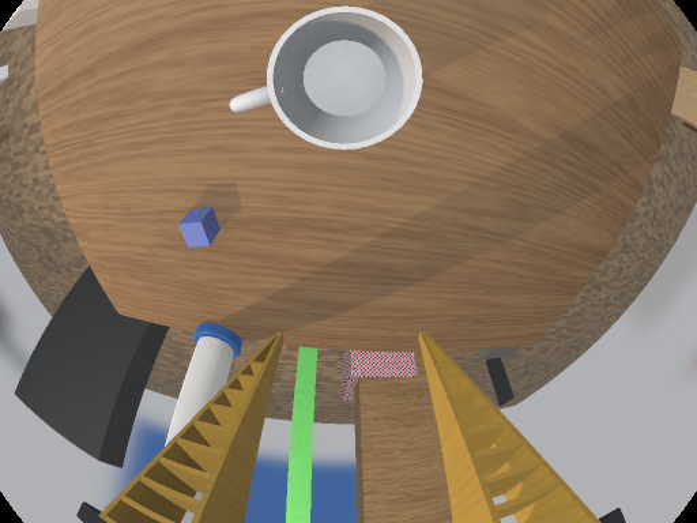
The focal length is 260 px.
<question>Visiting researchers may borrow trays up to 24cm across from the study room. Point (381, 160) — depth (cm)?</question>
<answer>22.1</answer>
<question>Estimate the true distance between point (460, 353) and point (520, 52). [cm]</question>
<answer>260.4</answer>
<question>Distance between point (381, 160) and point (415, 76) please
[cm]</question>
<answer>12.6</answer>
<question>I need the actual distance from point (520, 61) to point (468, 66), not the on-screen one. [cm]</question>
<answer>5.7</answer>
